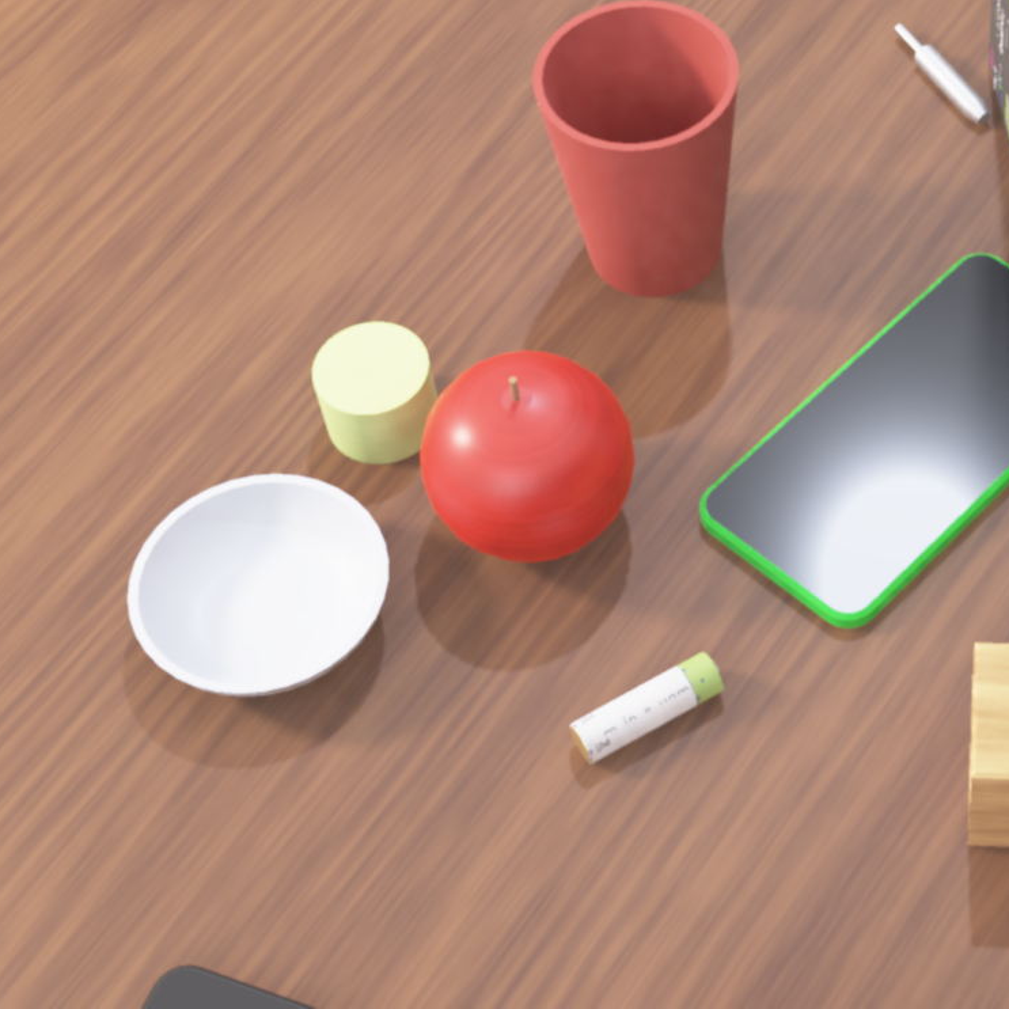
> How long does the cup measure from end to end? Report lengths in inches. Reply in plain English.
About 4.1 inches.
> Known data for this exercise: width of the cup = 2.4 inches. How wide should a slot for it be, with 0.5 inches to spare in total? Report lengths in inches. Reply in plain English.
Going by the figure you gave, it's 2.9 inches.
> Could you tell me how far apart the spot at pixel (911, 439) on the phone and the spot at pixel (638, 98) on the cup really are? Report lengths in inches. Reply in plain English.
6.3 inches
